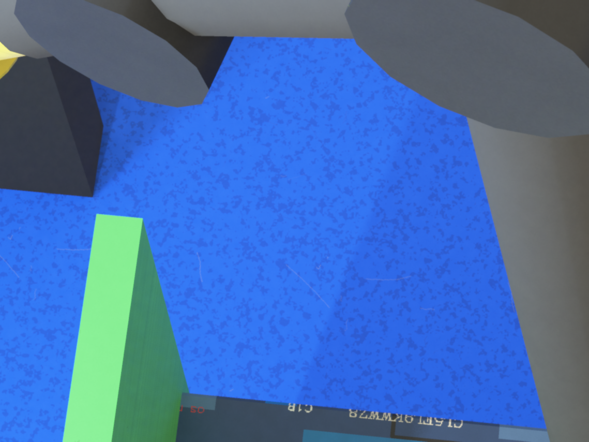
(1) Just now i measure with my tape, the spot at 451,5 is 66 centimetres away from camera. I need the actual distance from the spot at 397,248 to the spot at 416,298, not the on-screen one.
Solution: 7.1 centimetres
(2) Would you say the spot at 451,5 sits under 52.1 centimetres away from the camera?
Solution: no
